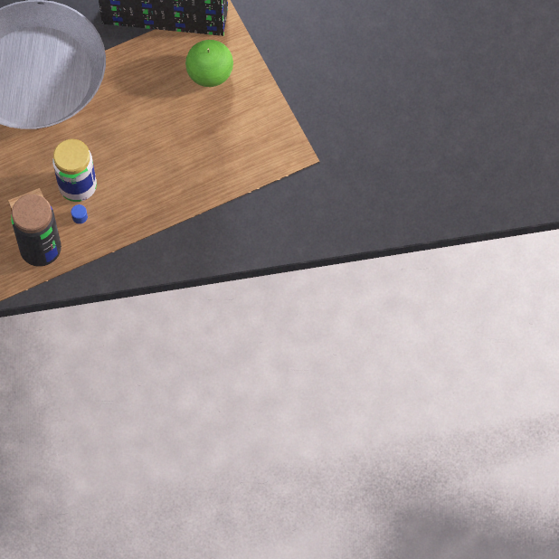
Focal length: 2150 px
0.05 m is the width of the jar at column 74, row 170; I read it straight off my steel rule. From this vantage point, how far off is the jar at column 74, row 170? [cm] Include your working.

Actual size ≈ 5.0 cm, as given
Endpoints: (55, 174), (93, 166)
Apparent size = sqrt((93 - 55)^2 + (174 - 166)^2) = 39 px
Distance = focal length * actual size / apparent size = 2150 * 5.0 / 39 = 275.6 cm
